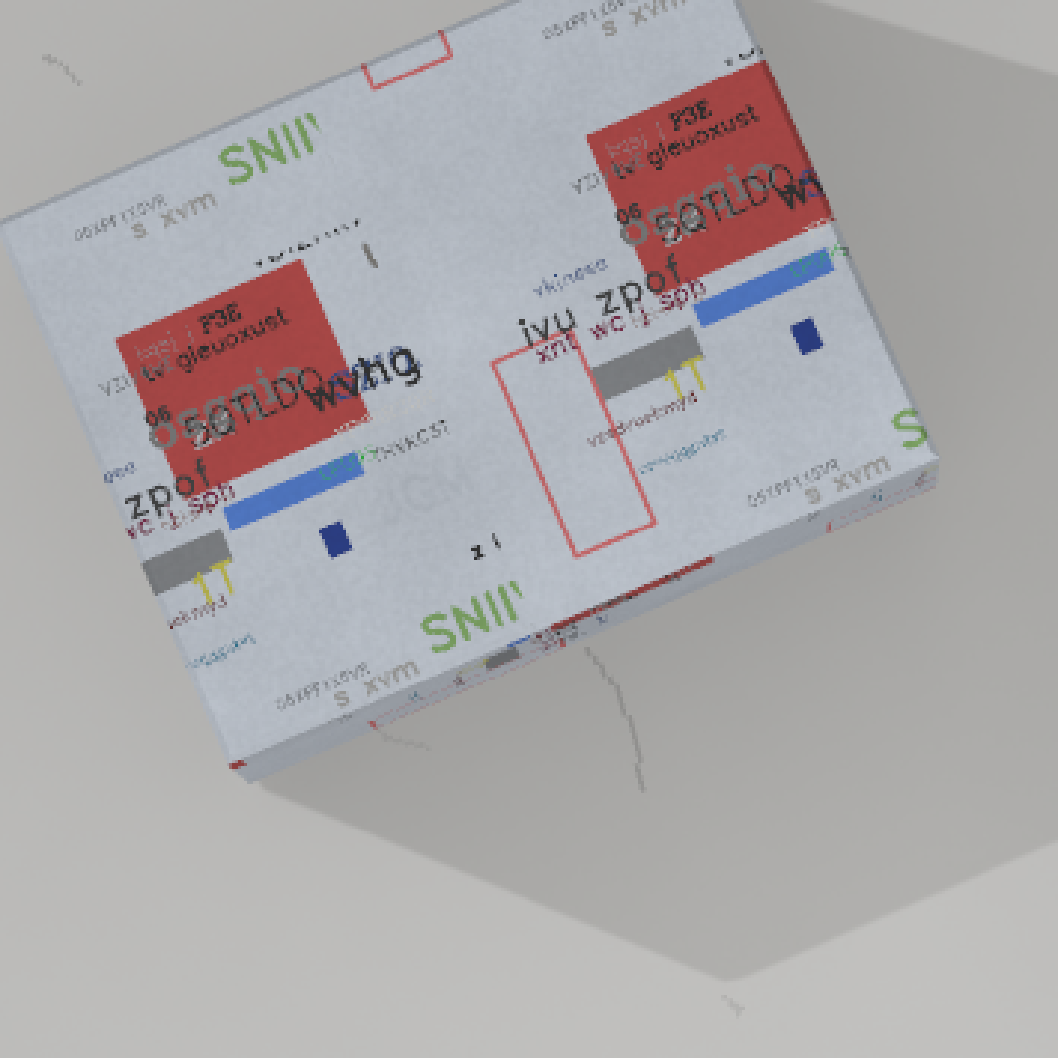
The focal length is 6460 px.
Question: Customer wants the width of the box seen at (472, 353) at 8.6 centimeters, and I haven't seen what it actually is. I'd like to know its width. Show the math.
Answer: Distance from the camera ≈ 72.5 cm
Opposite edges: (118, 504), (824, 199)
Span in the image = √((824 − 118)² + (504 − 199)²) = 769 px
Real span = distance from the camera × span in the image / focal length = 72.5 × 769 / 6460 = 8.6 cm
